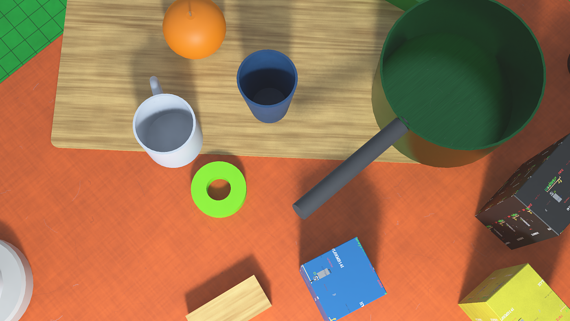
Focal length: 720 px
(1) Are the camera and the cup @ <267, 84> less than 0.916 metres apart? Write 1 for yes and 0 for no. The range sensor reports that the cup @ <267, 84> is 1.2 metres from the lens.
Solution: 0
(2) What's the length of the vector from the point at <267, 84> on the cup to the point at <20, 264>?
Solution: 0.488 metres
